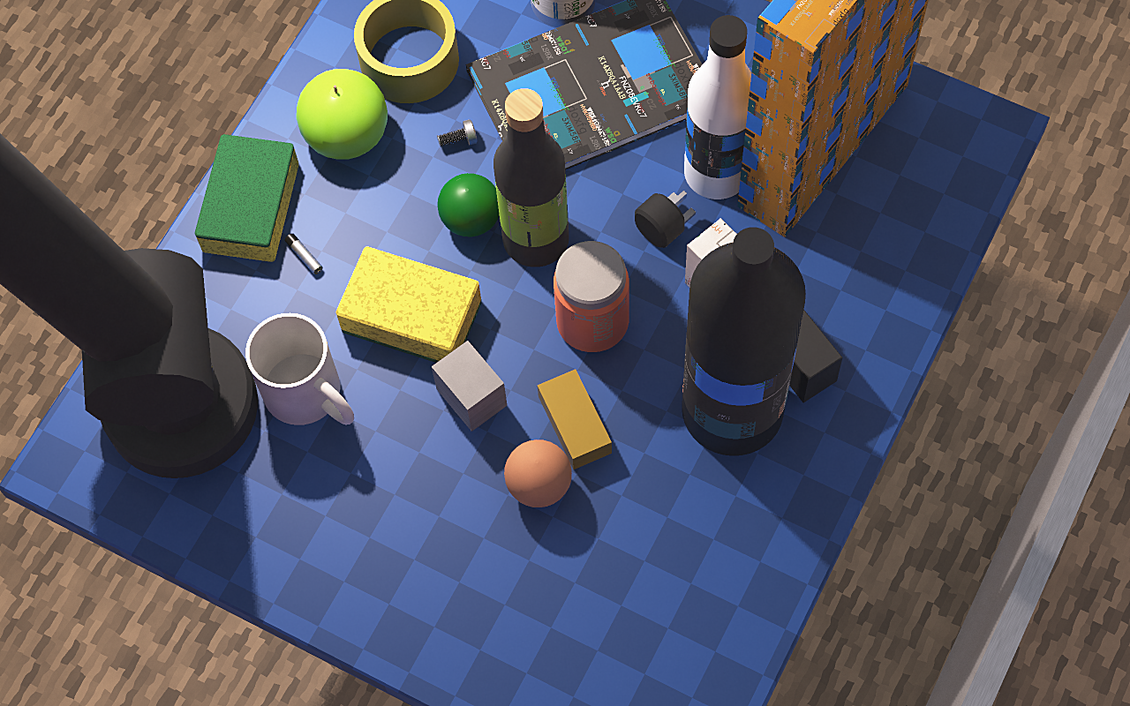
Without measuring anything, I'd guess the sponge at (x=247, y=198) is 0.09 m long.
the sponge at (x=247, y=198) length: 0.11 m
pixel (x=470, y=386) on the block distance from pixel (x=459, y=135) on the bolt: 0.27 m
